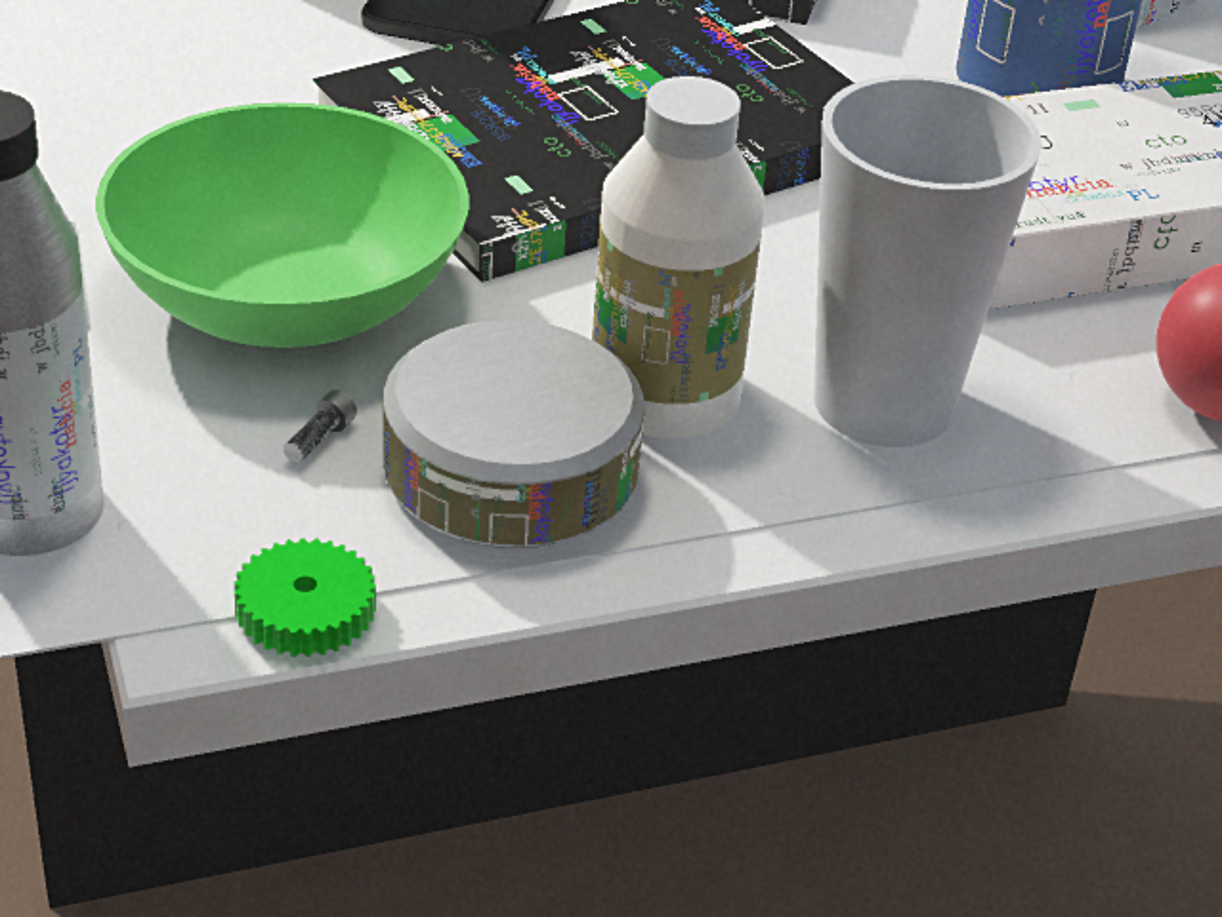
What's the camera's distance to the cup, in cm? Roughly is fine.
It's roughly 73 centimetres from the lens.

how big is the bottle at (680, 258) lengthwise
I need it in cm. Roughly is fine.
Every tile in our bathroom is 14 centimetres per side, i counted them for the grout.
About 12 centimetres, I think.

